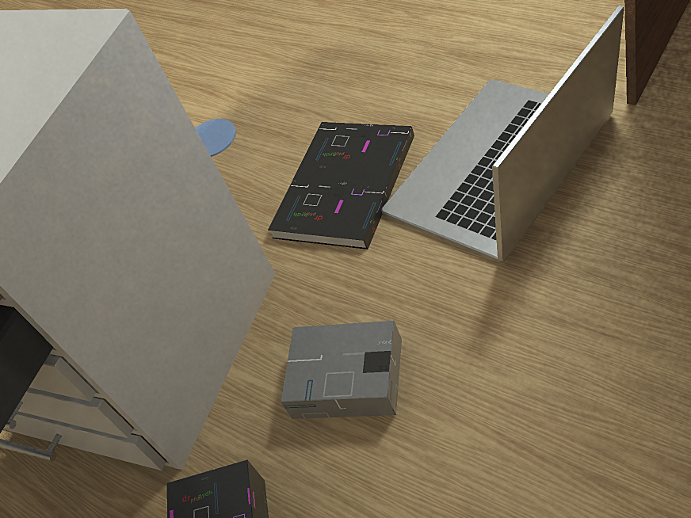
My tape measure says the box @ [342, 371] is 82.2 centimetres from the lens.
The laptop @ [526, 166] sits 82.6 centimetres from the camera.
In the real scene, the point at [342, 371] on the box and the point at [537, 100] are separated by 43.4 centimetres, point to point.
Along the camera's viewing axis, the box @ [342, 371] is 82.2 centimetres out.
